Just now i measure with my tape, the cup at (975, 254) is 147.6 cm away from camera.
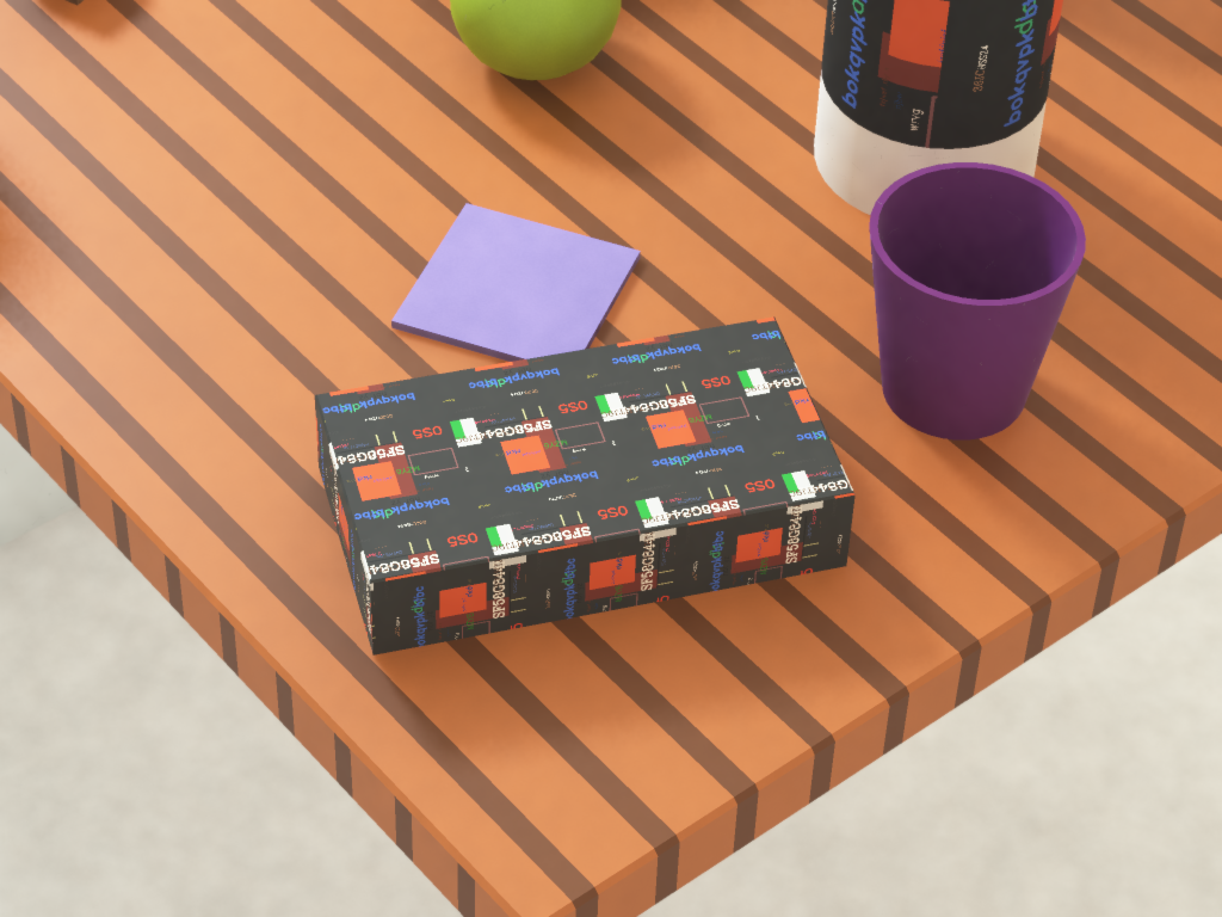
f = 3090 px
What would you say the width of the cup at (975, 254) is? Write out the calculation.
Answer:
Depth = 147.6 cm, as given
Edges: (873, 263), (1052, 333)
Size in pixels = √((1052 − 873)² + (333 − 263)²) = 192 px
Physical size = depth × size in pixels ÷ focal length = 147.6 × 192 ÷ 3090 = 9.2 cm
